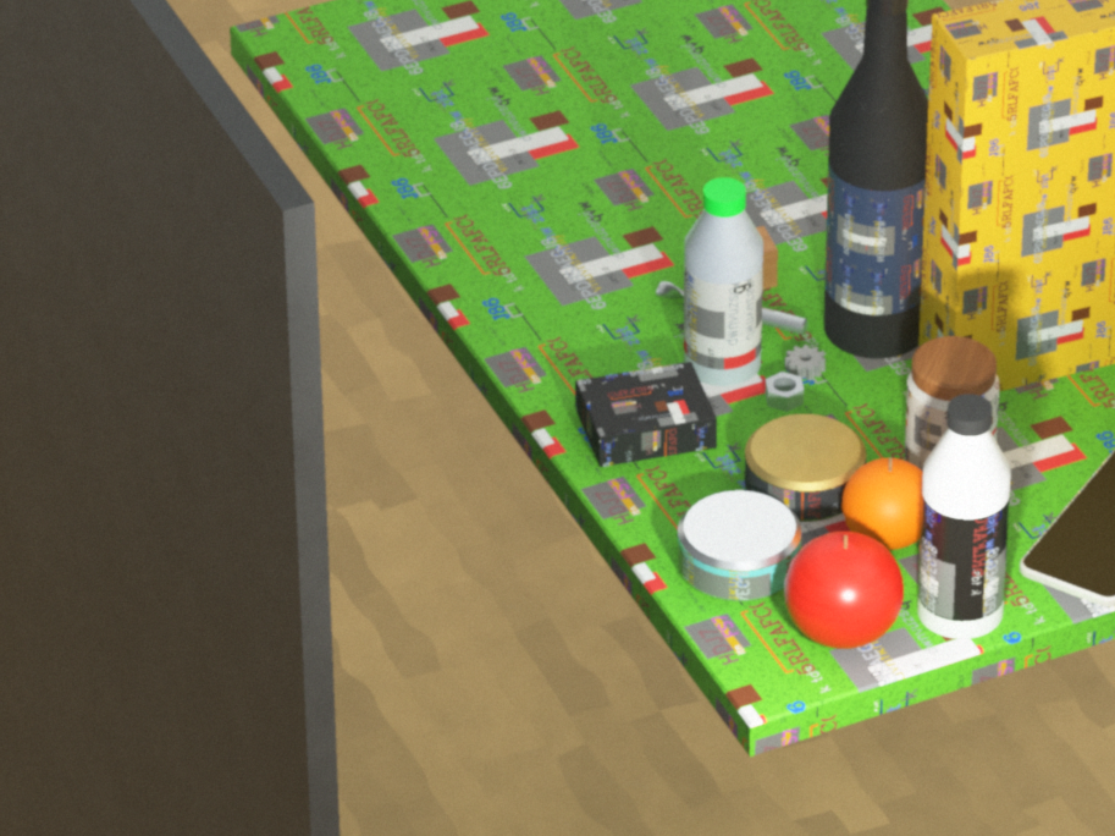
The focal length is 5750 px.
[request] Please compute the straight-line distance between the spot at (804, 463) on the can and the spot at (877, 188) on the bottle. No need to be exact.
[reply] 0.2 metres
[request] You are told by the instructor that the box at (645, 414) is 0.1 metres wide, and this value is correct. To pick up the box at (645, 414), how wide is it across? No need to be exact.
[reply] 0.1 metres
